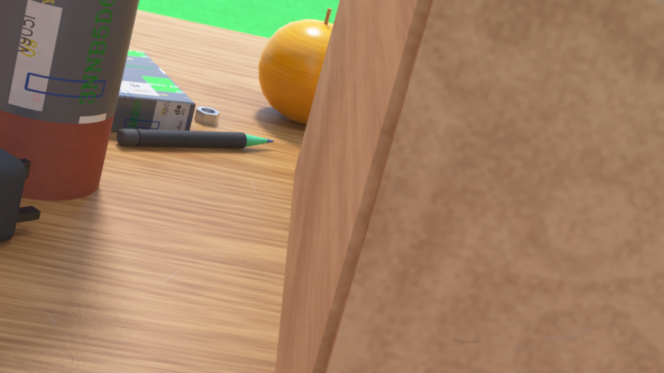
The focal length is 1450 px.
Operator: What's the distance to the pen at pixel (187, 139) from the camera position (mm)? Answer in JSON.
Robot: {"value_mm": 806}
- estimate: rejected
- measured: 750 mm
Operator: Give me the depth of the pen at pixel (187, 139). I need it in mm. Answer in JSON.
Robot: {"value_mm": 750}
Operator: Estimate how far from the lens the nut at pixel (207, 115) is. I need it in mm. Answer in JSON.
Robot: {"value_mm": 798}
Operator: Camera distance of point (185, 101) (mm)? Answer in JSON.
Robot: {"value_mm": 762}
